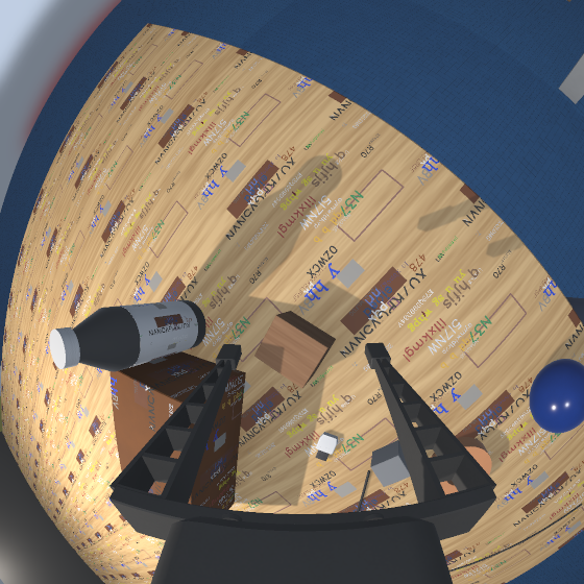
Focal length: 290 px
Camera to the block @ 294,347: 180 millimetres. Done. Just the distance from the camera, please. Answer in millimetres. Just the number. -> 180
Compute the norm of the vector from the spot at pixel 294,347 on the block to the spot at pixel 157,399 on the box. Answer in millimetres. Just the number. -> 96
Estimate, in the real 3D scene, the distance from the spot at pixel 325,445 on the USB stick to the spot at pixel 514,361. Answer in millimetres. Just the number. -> 157
